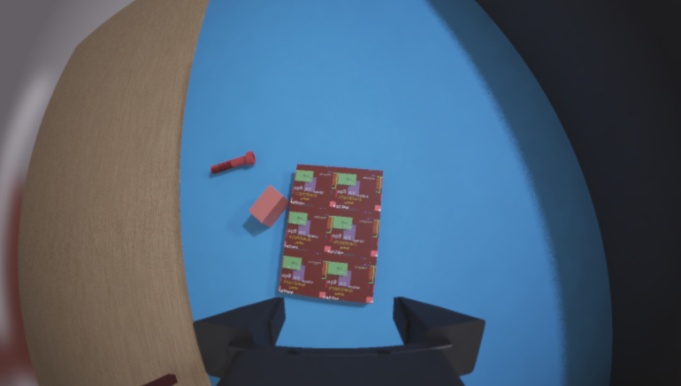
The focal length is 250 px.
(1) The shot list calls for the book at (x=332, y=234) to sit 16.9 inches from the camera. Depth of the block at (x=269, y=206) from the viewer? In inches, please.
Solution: Around 14.4 inches.
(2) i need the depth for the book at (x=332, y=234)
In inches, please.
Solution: Around 14.7 inches.
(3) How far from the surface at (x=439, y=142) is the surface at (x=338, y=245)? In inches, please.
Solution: Around 10 inches.
